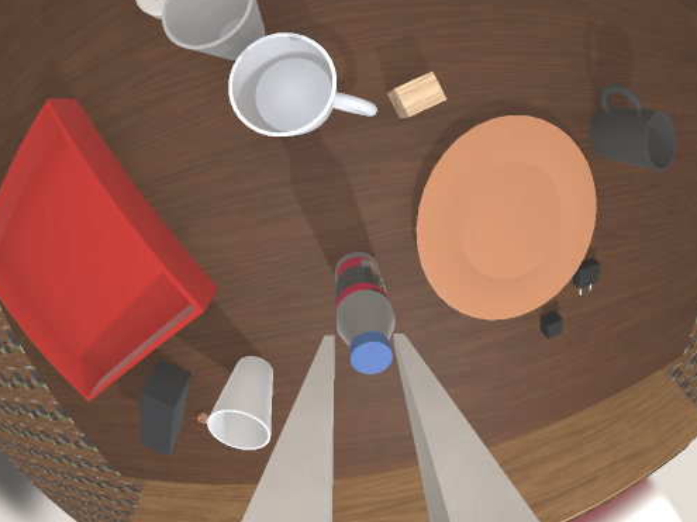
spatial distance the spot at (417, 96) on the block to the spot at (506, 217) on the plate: 17.3 centimetres.
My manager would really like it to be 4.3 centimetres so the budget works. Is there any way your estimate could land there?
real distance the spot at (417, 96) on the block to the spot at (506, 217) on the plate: 17.3 centimetres.
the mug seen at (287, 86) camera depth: 28.3 centimetres.
